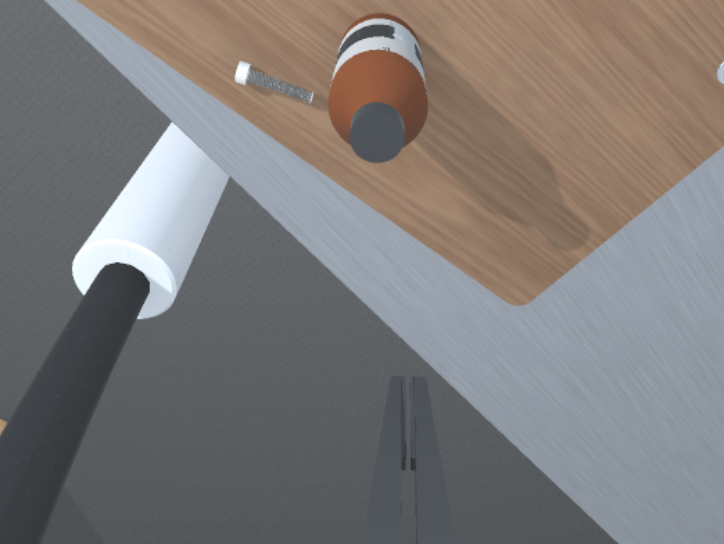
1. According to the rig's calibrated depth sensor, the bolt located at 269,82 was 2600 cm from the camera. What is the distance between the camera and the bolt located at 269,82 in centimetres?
About 44.4 cm, going by the photo. Is 2600 cm a typo?
